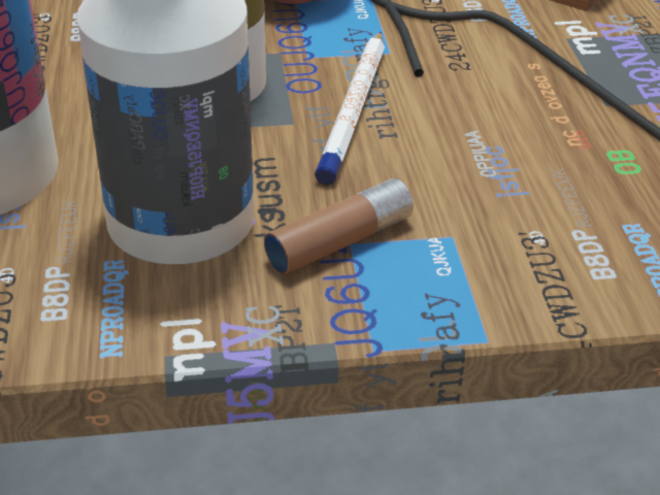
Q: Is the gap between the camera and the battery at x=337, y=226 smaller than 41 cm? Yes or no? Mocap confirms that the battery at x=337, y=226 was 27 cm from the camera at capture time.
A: Yes
